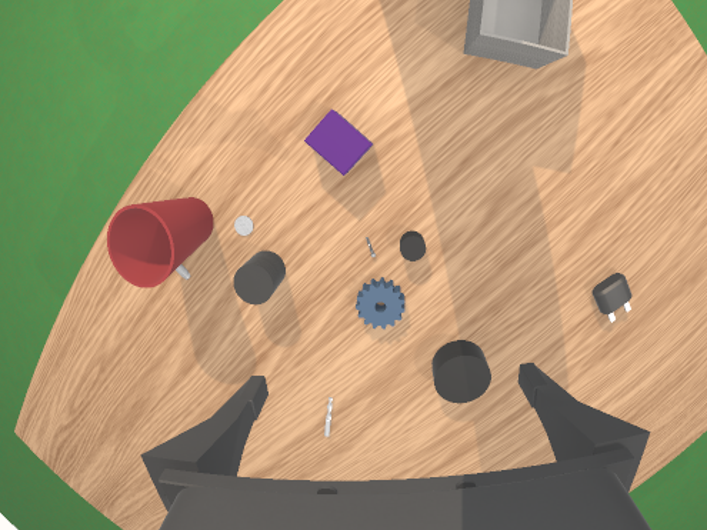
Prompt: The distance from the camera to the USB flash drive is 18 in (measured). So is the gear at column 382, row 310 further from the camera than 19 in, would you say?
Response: No

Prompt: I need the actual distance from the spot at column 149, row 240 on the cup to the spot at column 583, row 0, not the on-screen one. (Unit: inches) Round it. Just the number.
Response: 19

